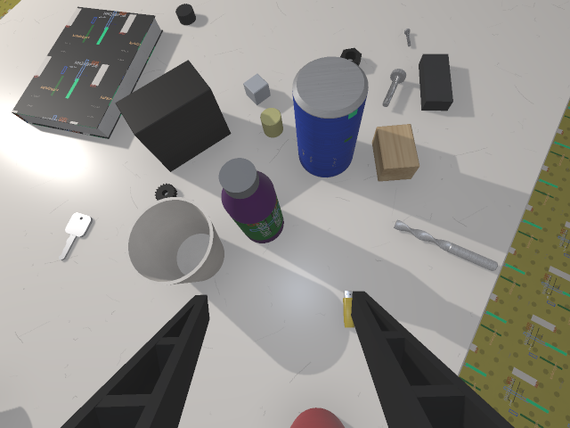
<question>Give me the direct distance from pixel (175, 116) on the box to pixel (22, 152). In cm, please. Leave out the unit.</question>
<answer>26.7</answer>
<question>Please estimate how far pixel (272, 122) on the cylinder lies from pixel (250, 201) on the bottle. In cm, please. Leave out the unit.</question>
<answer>15.3</answer>
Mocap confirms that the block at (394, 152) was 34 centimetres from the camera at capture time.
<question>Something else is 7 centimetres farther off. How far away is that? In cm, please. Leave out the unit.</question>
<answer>41</answer>
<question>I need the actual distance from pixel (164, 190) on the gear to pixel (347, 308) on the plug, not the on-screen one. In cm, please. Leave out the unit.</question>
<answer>26.2</answer>
